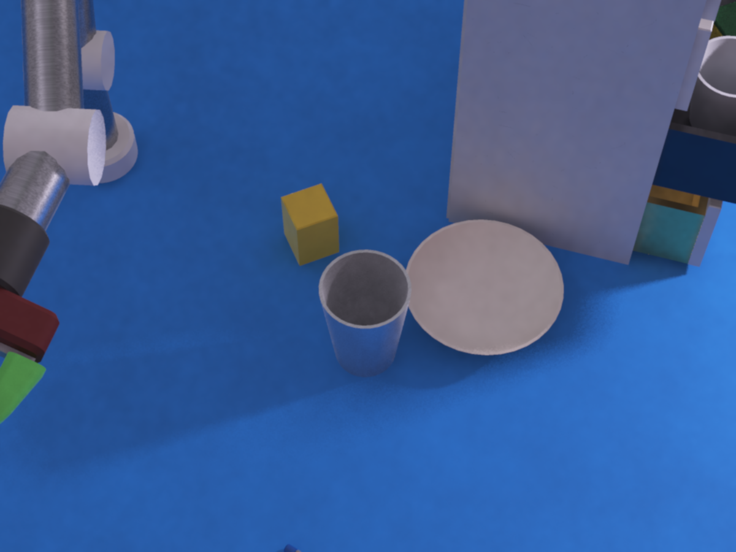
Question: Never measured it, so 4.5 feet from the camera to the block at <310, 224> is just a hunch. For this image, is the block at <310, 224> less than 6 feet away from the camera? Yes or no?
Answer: yes

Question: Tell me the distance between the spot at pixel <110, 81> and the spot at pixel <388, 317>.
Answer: 1.2 feet

